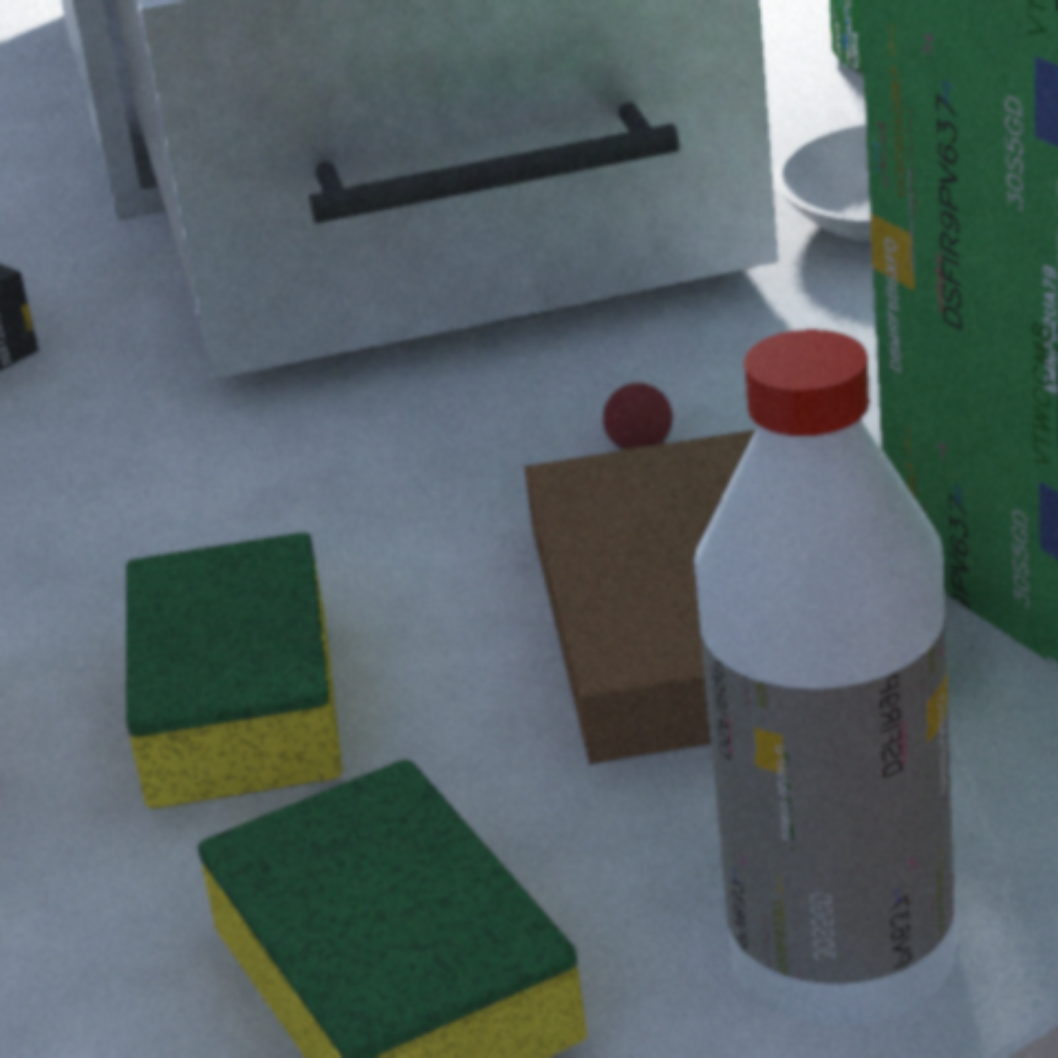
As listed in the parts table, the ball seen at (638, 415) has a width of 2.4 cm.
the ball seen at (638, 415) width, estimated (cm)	2.4
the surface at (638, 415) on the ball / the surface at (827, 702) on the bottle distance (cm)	31.1
